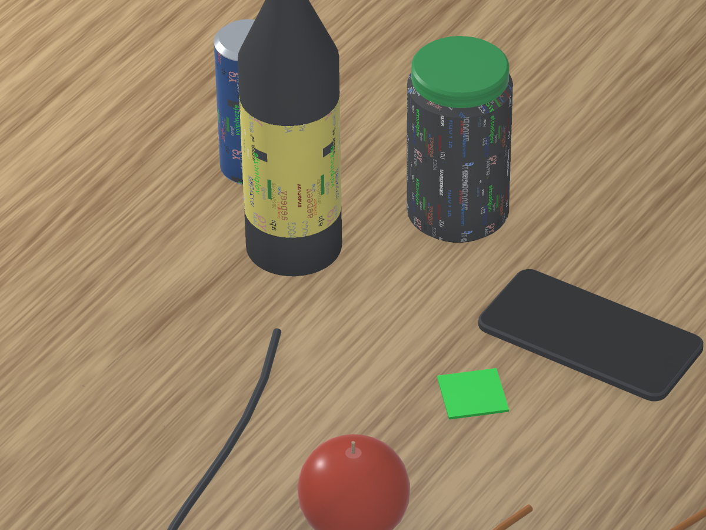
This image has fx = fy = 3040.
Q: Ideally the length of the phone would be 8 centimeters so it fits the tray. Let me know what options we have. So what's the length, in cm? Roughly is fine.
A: My estimate is 16 centimeters.
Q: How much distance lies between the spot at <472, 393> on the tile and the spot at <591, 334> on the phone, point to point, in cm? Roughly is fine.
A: Close to 11 centimeters.
